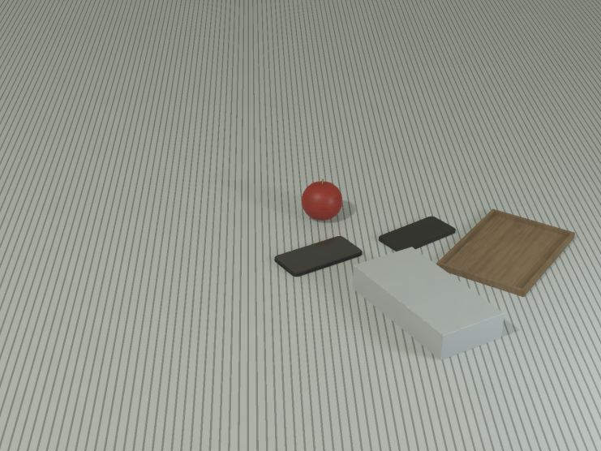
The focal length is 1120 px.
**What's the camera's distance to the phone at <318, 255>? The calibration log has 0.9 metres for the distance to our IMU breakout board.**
It's roughly 1.97 metres from the lens.

